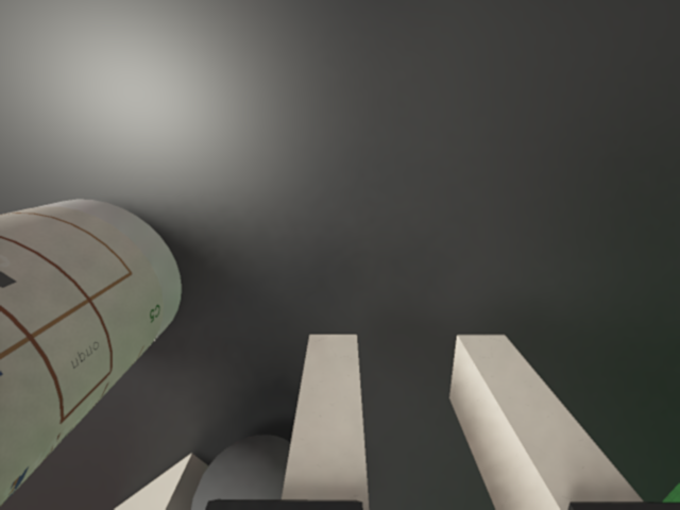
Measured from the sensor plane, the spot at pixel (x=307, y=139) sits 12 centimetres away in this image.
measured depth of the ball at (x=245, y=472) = 12.9 centimetres
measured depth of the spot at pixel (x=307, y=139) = 12 centimetres
